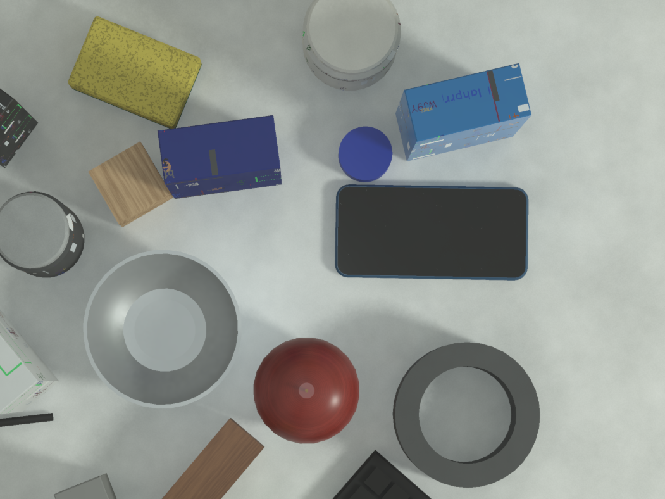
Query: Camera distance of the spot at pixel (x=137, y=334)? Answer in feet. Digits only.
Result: 6.7
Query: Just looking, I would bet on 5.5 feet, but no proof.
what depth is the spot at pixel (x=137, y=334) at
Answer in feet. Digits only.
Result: 6.7
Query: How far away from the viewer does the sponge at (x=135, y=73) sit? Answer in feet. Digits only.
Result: 6.6
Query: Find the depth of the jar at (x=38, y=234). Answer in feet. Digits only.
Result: 6.3
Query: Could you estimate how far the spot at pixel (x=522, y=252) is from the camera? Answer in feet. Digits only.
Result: 6.7
